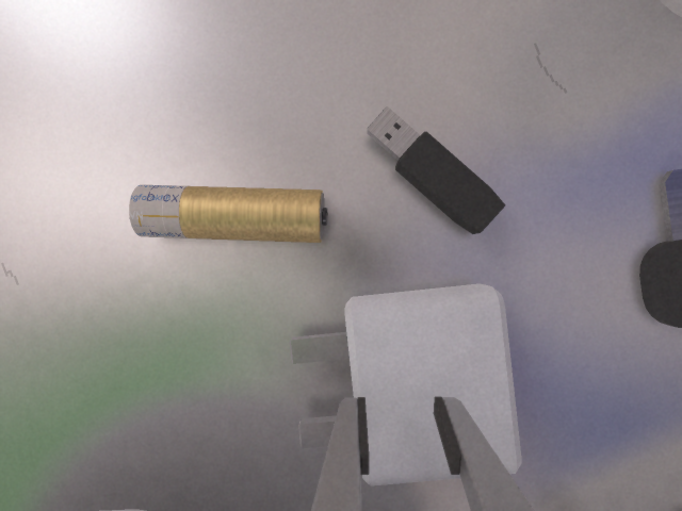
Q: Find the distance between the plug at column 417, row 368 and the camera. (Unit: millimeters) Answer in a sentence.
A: Along the camera's viewing axis, the plug at column 417, row 368 is 106 mm out.
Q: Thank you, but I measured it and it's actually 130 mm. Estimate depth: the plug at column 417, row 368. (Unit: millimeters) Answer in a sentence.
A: The camera is separated from the plug at column 417, row 368 by 130 mm.
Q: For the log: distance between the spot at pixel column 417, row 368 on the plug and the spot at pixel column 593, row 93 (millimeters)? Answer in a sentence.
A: Measured in 3D, the distance from the spot at pixel column 417, row 368 on the plug to the spot at pixel column 593, row 93 is 112 mm.
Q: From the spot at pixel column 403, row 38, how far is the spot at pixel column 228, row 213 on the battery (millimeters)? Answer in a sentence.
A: Taking depth into account, the spot at pixel column 228, row 213 on the battery and the spot at pixel column 403, row 38 are 86 mm apart.
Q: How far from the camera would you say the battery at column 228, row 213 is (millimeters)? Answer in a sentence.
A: Measured from the camera, the battery at column 228, row 213 is 140 mm away.
